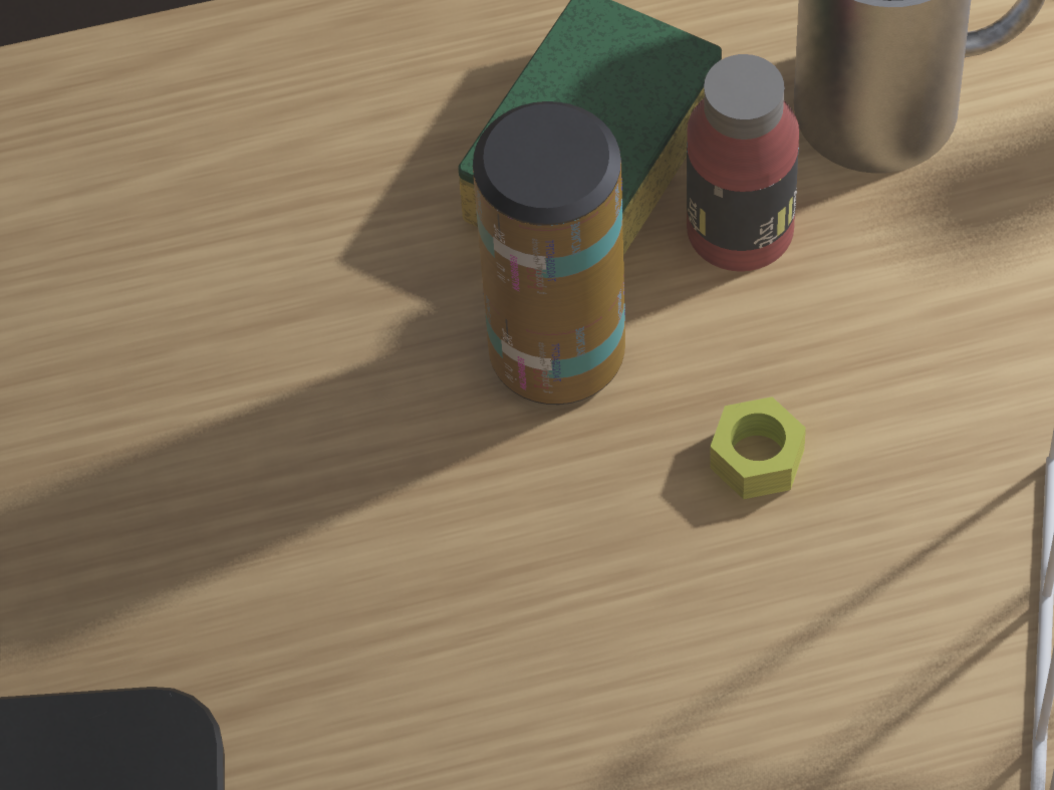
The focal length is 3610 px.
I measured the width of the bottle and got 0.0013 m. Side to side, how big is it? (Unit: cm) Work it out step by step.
0.0013 m can't be right, so I'll go by the picture.
Depth ≈ 137.5 cm
Edges: (687, 163), (797, 163)
Apparent size = 797 − 687 = 110 px
Real size = depth × apparent size ÷ focal length = 137.5 × 110 ÷ 3610 = 4.2 cm
